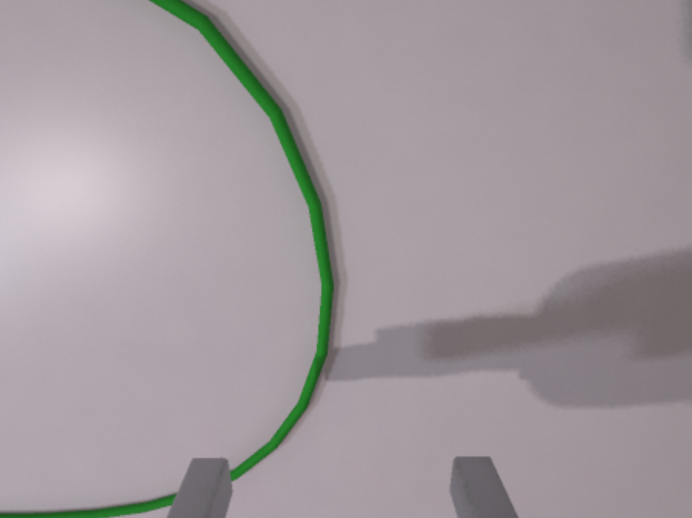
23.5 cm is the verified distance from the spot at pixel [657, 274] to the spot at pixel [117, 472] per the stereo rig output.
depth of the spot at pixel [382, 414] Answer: 16.8 cm
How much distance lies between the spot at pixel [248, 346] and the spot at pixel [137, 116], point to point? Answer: 8.6 cm
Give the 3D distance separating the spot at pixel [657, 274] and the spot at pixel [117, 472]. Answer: 23.5 cm
